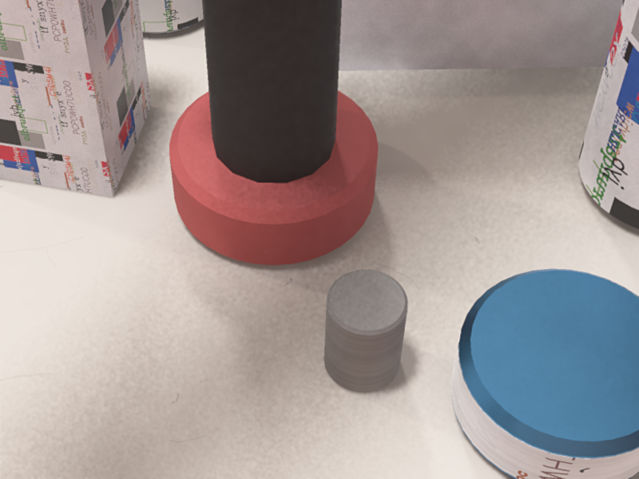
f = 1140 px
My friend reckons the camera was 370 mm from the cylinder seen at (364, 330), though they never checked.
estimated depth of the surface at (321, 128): 466 mm
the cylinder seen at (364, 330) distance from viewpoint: 421 mm
